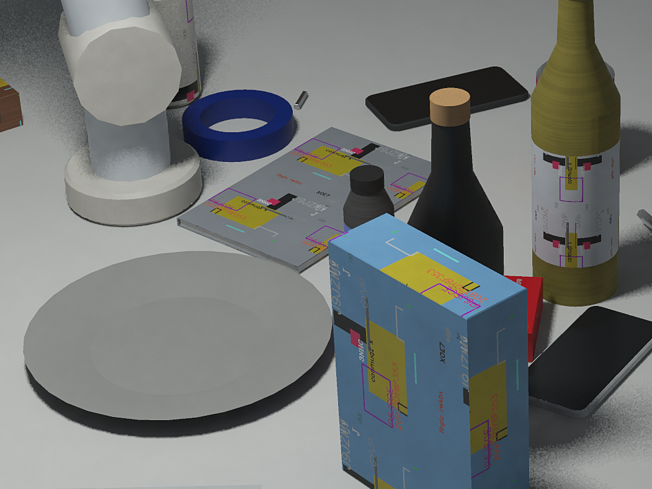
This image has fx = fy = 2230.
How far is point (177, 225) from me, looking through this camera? Around 2.12 metres
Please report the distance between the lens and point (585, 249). Around 1.93 metres
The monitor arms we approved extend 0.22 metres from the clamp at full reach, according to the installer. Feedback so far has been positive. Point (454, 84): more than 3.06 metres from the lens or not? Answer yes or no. No
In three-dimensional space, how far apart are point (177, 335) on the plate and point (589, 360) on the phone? Around 0.36 metres
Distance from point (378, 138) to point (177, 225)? Around 0.25 metres
